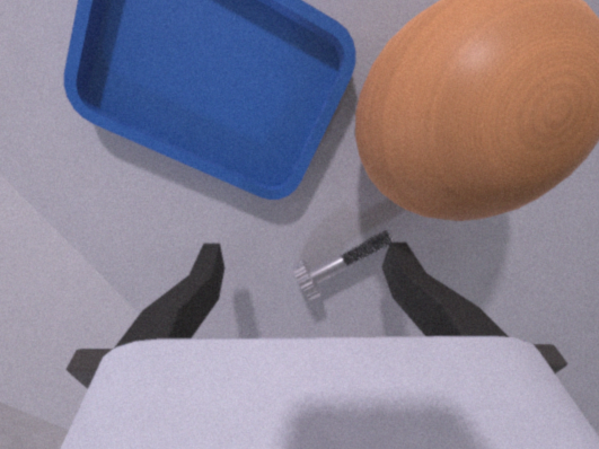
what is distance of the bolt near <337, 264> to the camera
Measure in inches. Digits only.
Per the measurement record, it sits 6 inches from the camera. 6
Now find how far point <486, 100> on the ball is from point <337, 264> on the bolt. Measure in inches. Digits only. 4
